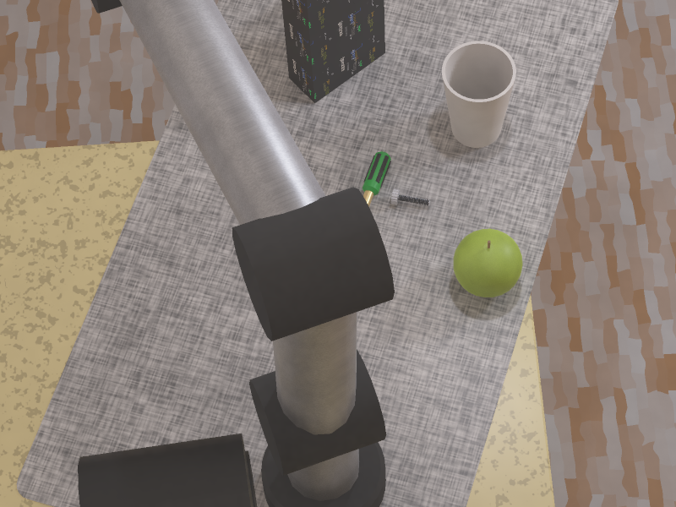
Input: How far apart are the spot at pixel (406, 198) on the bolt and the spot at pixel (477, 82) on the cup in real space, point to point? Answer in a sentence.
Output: The direct distance between the spot at pixel (406, 198) on the bolt and the spot at pixel (477, 82) on the cup works out to 0.13 m.
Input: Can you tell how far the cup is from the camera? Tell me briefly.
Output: The camera is separated from the cup by 1.91 m.
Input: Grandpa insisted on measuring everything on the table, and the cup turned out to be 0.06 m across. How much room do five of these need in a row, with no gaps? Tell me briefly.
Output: That comes to 0.3 m.
